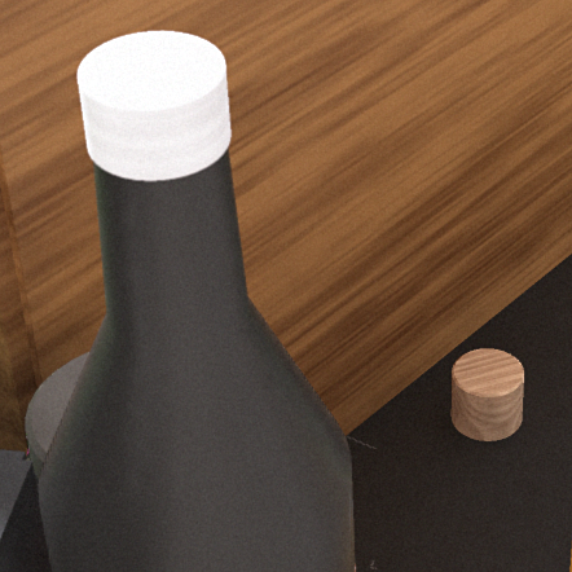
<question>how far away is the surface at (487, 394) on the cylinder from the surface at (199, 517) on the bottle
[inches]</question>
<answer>Around 11.9 in</answer>
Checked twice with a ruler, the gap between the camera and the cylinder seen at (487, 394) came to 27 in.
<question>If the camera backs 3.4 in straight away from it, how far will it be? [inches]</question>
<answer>30.4 in</answer>
